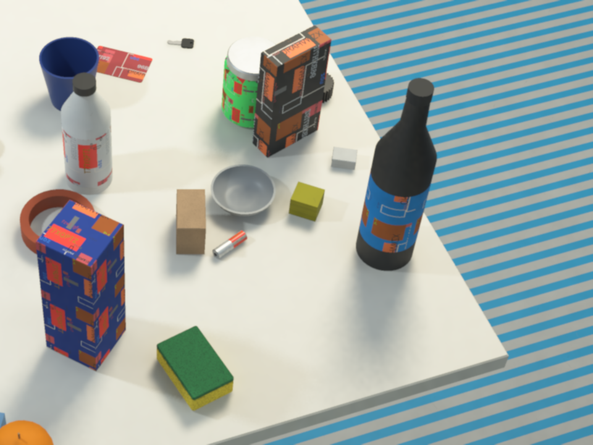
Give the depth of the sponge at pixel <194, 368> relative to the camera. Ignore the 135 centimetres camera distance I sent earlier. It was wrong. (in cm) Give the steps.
Real size ~ 6.3 cm
Endpoints: (173, 382), (216, 353)
Apparent size = sqrt((216 - 173)**2 + (382 - 353)**2) = 52 px
Focal length ~ 1330 px
Distance = focal length * real size / apparent size = 1330 * 6.3 / 52 = 161.1 cm
